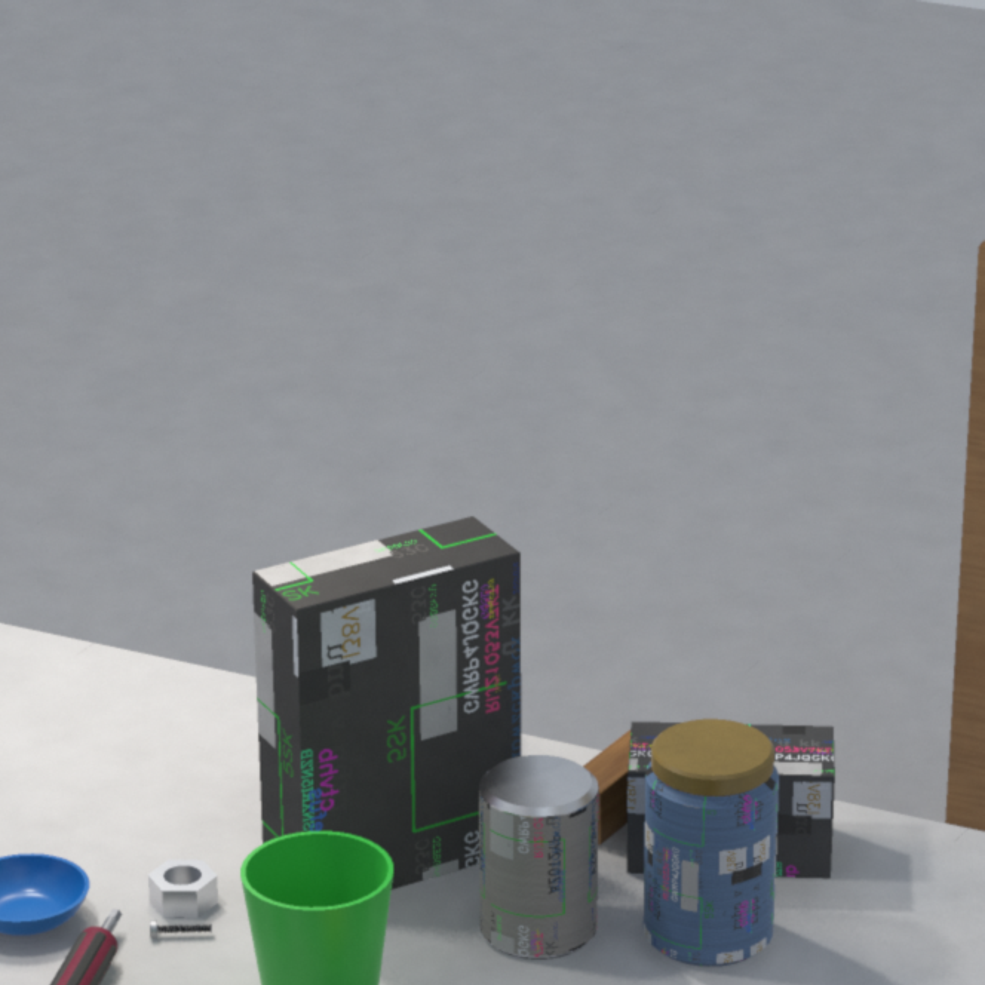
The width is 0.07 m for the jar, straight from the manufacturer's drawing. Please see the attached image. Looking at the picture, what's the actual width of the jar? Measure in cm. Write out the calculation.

True span ≈ 7.0 cm (given)
There's nothing to calculate: the width is 7.0 cm.
